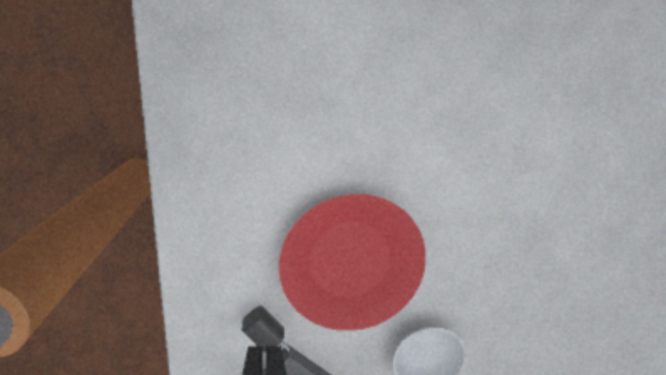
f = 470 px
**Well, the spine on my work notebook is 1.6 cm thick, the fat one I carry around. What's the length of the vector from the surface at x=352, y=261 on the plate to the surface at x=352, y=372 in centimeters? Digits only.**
14

